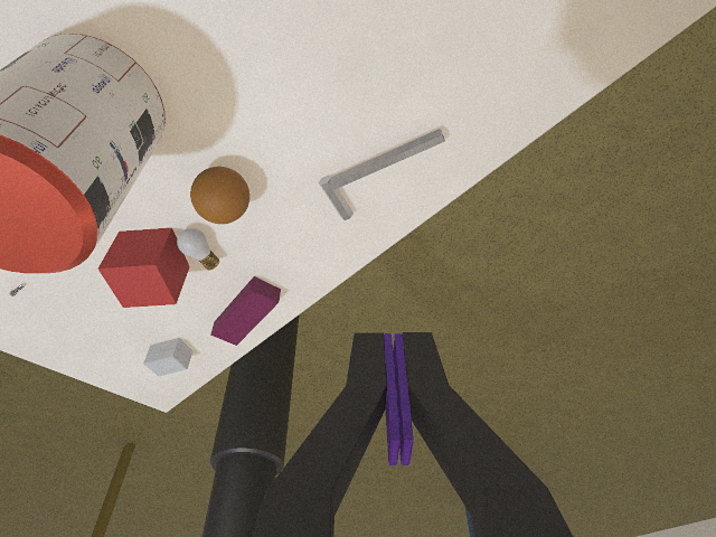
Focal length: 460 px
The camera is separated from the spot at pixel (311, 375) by 202.2 cm.
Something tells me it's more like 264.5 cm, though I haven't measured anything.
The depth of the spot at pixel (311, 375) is 202.2 cm.
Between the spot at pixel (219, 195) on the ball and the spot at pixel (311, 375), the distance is 182.7 cm.
